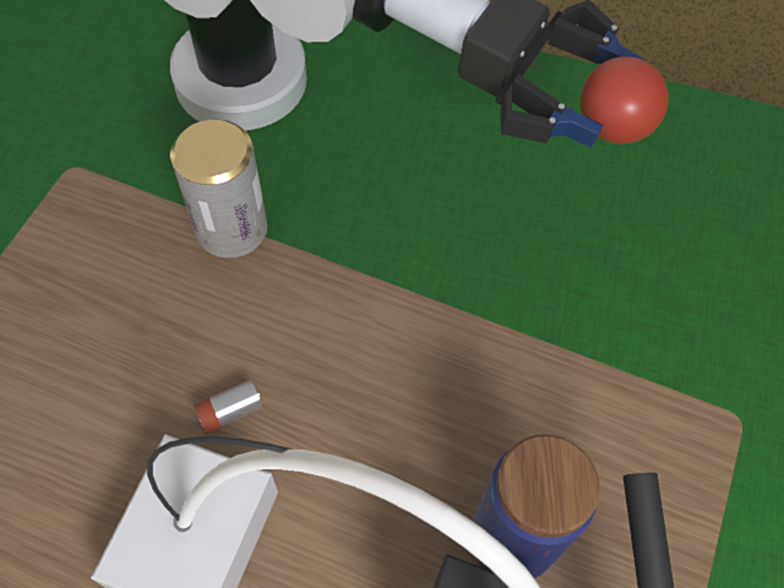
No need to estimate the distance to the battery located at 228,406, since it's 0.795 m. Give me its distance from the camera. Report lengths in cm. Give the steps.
Distance from the camera ~ 79.5 cm, as given
No estimate is needed, so the answer is 79.5 cm.
